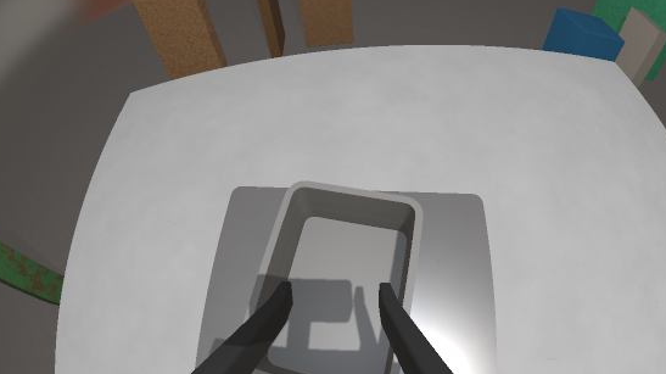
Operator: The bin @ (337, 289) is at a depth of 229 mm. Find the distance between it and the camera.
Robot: 229 mm
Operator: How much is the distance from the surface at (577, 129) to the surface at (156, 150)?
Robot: 550 mm
